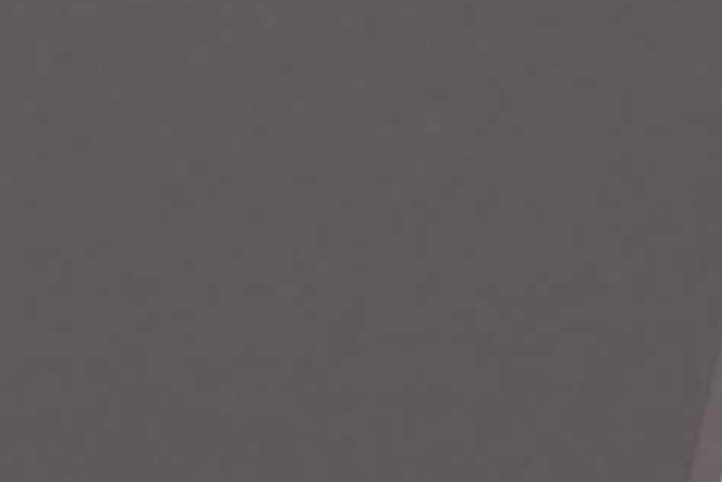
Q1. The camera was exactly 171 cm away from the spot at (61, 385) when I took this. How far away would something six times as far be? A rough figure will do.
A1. 1026 cm

